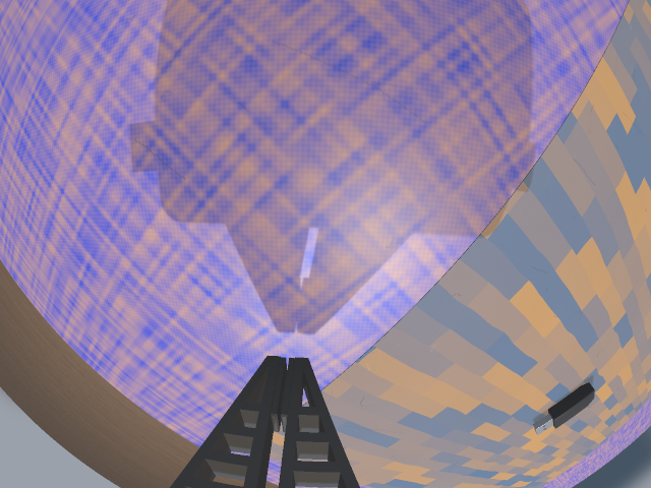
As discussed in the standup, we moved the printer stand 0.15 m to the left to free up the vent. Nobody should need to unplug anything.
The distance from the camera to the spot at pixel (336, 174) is 0.077 m.
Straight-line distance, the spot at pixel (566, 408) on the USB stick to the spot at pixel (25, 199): 0.294 m.
